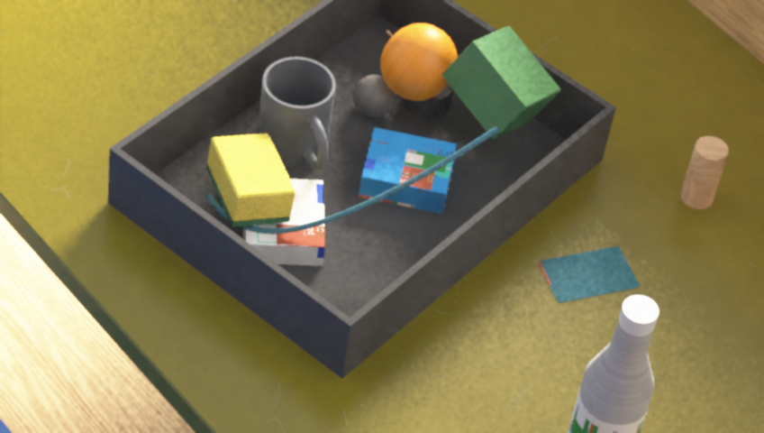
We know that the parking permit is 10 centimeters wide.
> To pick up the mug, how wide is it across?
7 centimeters
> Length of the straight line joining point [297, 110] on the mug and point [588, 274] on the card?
32 centimeters
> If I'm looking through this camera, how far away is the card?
219 centimeters
